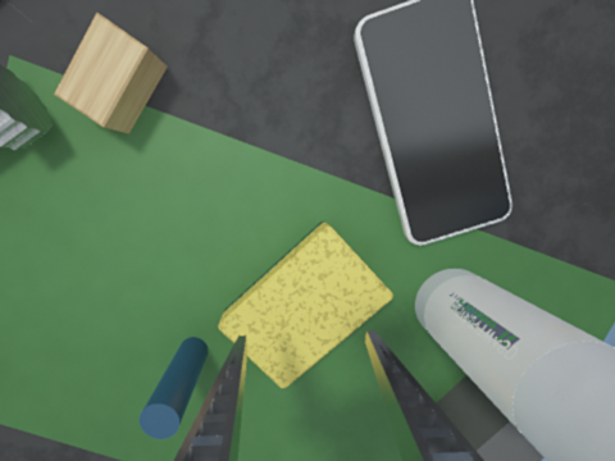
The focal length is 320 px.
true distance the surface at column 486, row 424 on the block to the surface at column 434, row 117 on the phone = 19.6cm.
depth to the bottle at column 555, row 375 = 12.7cm.
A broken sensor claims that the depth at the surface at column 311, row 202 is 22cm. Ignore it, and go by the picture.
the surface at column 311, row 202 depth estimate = 21.5cm.
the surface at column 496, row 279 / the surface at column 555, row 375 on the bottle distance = 11.7cm.
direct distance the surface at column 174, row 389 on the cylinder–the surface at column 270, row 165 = 14.5cm.
